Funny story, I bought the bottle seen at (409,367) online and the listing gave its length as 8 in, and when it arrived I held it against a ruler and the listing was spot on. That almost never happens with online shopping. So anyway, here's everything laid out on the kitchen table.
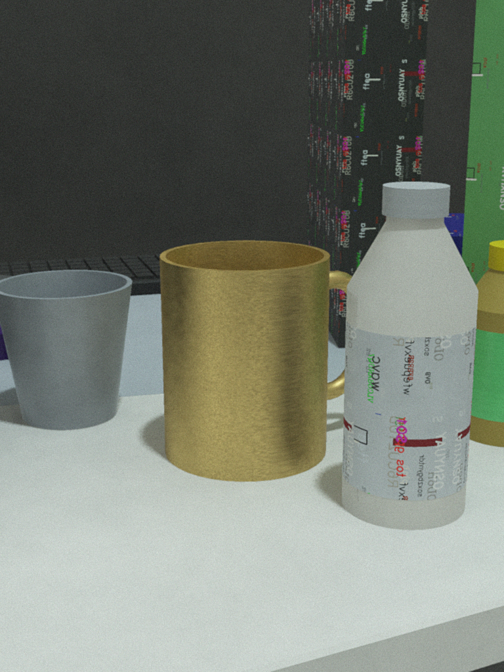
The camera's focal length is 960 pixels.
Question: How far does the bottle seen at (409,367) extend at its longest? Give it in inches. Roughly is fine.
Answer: 8 in

